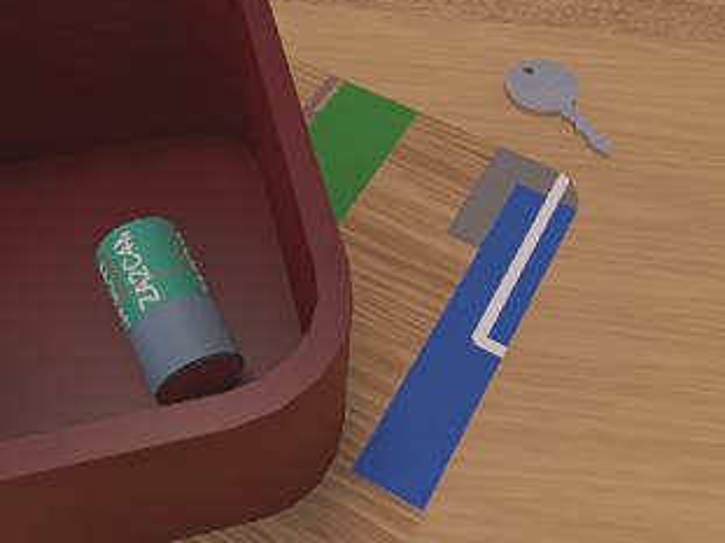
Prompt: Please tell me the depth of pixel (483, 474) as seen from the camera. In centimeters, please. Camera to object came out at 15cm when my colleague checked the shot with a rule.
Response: 15cm.

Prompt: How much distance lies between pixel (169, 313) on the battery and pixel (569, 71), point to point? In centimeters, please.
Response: Approximately 13.8cm.

